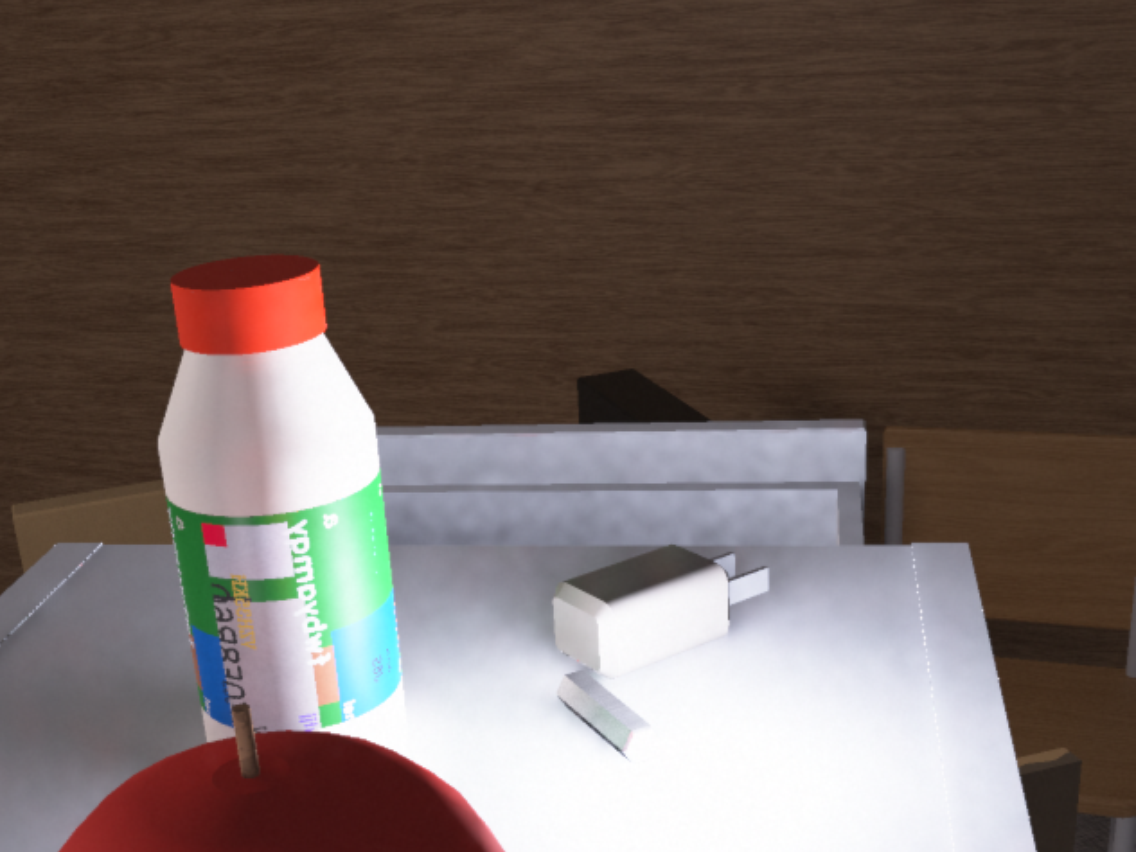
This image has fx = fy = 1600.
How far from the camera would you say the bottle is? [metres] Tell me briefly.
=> 0.32 meters, roughly.
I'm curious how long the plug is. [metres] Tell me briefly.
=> 0.058 meters end to end.
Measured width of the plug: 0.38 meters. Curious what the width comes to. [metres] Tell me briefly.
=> That 0.38 meters doesn't fit this picture. I'd estimate 0.026 meters.
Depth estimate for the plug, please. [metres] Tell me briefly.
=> Close to 0.378 meters.
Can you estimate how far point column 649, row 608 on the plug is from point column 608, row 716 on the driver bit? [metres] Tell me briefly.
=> 0.038 meters or so.
